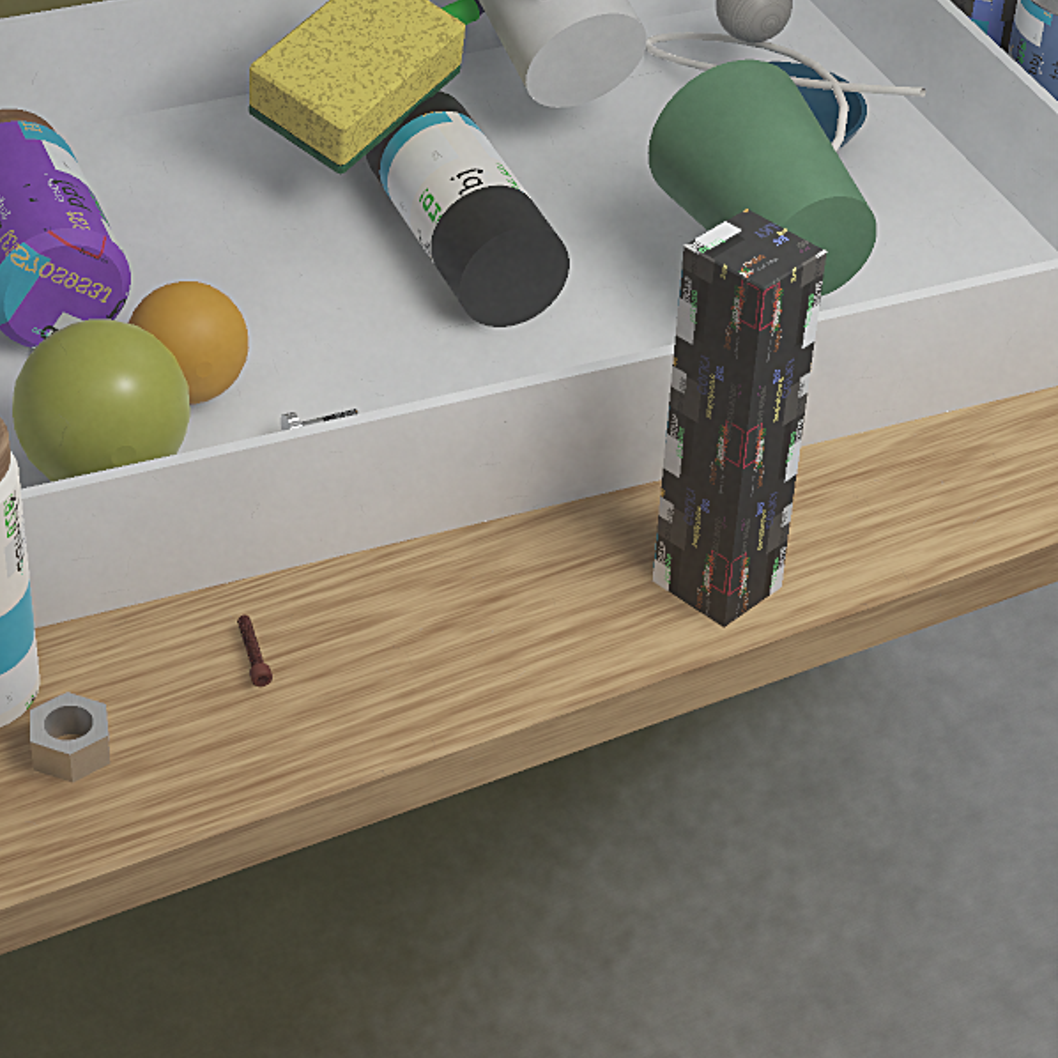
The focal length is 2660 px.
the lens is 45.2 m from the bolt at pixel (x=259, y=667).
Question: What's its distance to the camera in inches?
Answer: It looks closer to 45.2 inches, so I'd double-check that 45.2 m.

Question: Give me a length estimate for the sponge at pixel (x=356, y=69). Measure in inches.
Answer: about 4.2 inches

